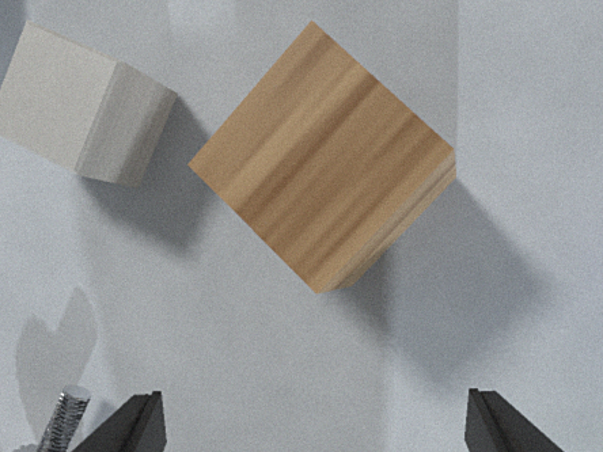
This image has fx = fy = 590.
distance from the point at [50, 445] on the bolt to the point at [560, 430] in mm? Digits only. 169
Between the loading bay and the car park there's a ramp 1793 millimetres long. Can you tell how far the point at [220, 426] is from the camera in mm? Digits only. 204
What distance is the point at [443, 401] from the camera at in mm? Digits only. 185
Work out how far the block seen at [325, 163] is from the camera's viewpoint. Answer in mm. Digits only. 149
